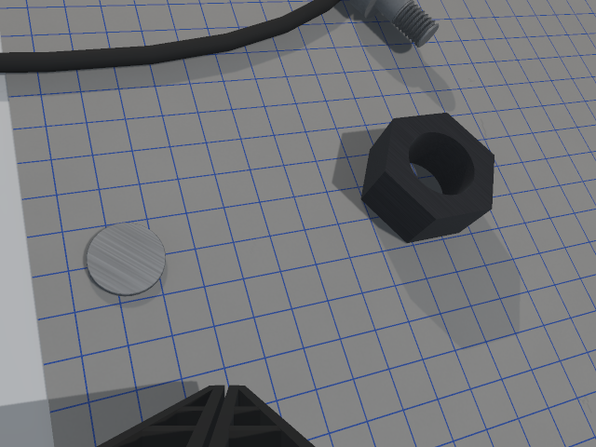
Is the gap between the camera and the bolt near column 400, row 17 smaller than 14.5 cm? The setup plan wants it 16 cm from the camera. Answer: no
